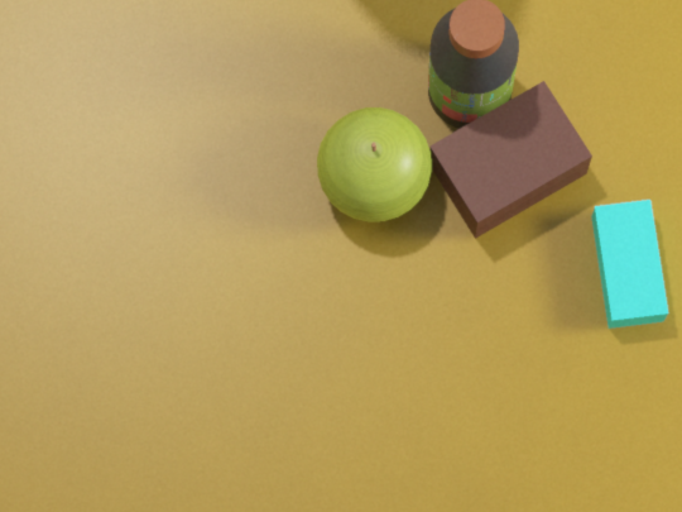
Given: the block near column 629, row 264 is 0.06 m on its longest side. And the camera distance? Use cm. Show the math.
True span = 6.0 cm (from the question)
Opposite edges: (620, 204), (638, 324)
Span in pixels = √((638 - 620)² + (324 - 204)²) = 121 px
Focal length ≈ 2220 px
Distance = focal length × true span / span in pixels = 2220 × 6.0 / 121 = 110.1 cm
